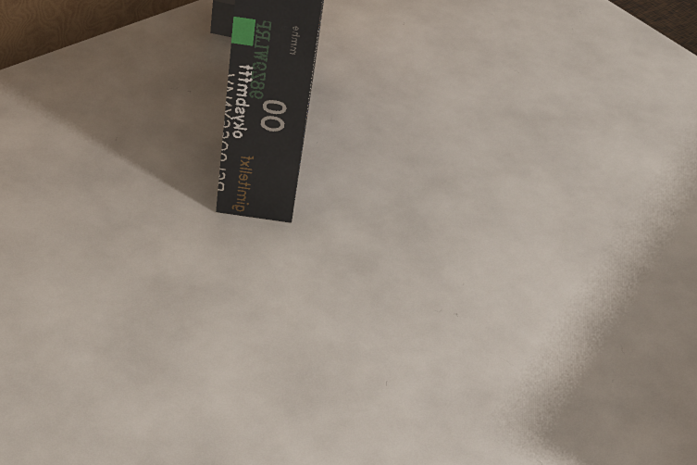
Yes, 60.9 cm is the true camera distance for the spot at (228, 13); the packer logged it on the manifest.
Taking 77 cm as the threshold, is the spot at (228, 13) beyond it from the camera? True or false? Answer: False
